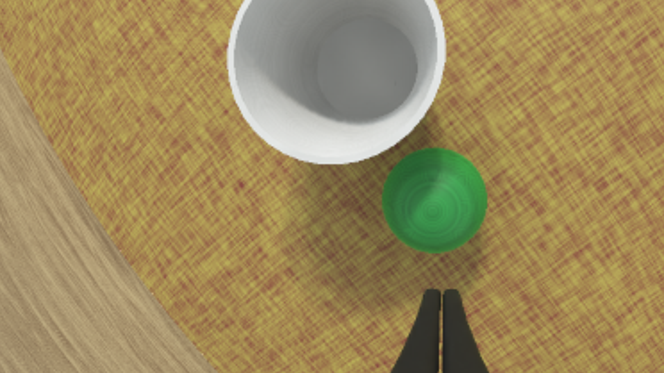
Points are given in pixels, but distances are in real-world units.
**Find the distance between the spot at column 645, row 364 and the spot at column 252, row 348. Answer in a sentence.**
A string stretched from the spot at column 645, row 364 to the spot at column 252, row 348 would measure 26.6 cm.

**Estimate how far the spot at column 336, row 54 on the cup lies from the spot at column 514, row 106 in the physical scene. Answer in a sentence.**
As the crow flies, the spot at column 336, row 54 on the cup to the spot at column 514, row 106 is 10.4 cm.

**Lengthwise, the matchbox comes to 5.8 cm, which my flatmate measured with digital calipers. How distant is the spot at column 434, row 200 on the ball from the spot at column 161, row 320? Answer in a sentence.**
From the spot at column 434, row 200 on the ball to the spot at column 161, row 320 it is 113.8 cm.

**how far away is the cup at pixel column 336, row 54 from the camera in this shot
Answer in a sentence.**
Along the camera's viewing axis, the cup at pixel column 336, row 54 is 26.4 cm out.

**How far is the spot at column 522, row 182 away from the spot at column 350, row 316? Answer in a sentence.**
Going straight from the spot at column 522, row 182 to the spot at column 350, row 316 covers 13.3 cm.

